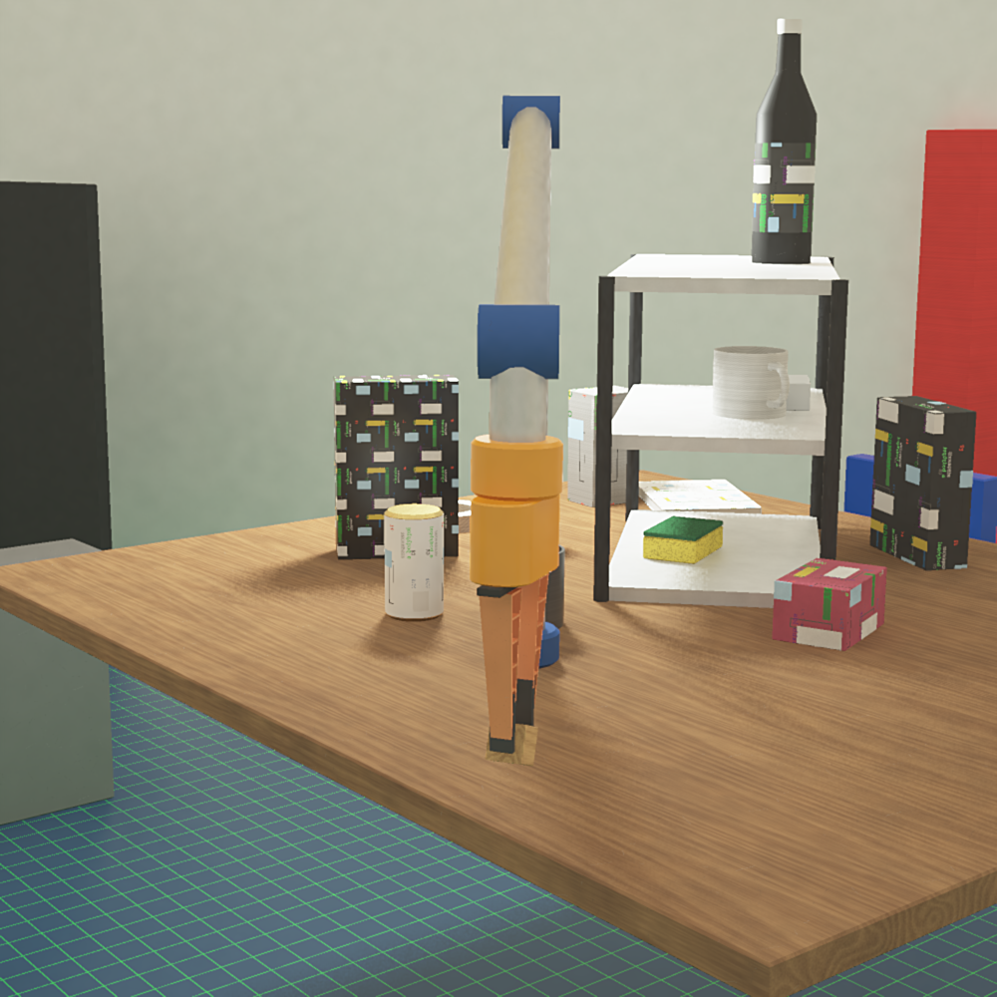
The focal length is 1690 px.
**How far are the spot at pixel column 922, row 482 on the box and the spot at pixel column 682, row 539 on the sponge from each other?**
0.32 metres

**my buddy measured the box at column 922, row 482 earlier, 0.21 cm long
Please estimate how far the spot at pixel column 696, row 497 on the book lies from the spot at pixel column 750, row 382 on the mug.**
0.48 metres

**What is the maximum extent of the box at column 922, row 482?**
0.21 cm can't be right. It looks like about 0.21 metres.

